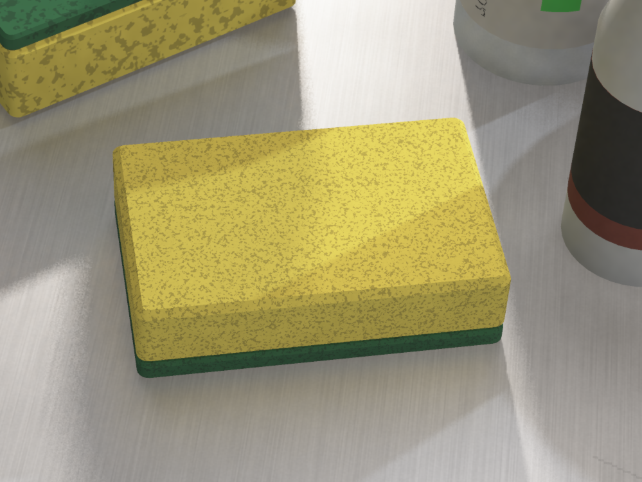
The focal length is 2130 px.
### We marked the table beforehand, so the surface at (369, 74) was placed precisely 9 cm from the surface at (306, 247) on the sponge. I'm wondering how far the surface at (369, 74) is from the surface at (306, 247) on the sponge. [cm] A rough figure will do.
The stated value is 9 cm.

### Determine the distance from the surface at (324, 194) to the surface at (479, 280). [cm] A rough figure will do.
It comes to 4 cm.

